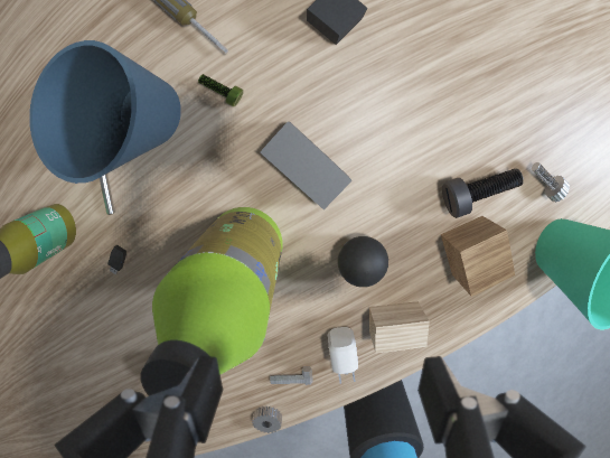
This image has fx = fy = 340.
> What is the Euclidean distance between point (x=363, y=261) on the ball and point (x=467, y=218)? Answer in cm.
10.6 cm
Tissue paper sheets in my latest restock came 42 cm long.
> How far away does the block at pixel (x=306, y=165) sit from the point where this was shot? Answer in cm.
23.6 cm
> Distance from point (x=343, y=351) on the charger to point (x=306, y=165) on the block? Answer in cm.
15.2 cm
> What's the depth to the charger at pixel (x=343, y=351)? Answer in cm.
27 cm
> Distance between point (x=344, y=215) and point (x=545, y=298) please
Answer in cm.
116.7 cm
